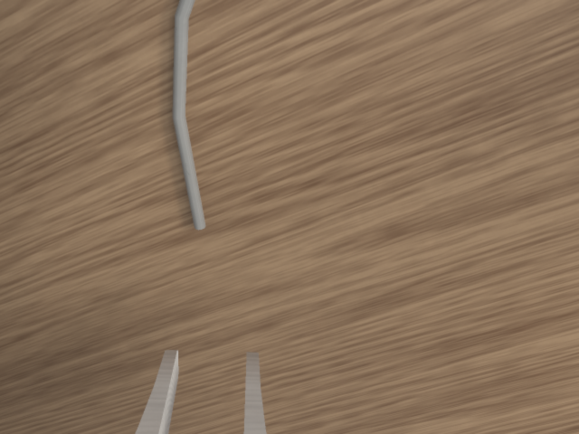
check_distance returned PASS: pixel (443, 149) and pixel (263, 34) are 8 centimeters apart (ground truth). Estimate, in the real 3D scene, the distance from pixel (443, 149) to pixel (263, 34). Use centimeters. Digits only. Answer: 8
